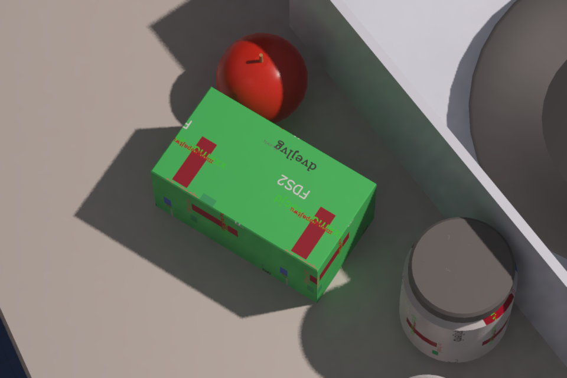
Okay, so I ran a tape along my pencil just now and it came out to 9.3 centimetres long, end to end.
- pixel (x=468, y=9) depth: 173 centimetres.
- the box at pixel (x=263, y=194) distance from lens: 161 centimetres.
